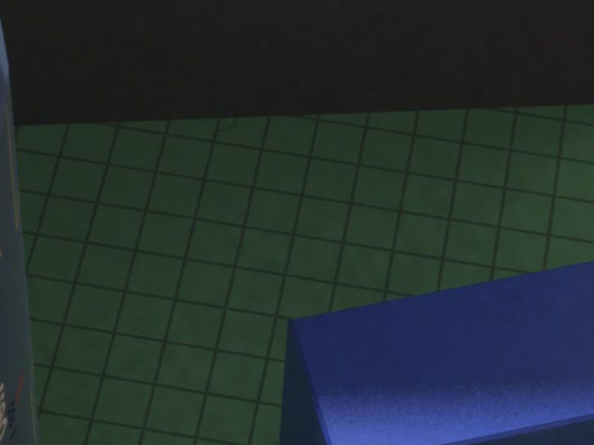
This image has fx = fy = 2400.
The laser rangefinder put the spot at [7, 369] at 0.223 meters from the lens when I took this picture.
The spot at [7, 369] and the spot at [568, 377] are 0.075 meters apart.
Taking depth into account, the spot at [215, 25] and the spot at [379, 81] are 0.026 meters apart.
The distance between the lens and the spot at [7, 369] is 0.223 meters.
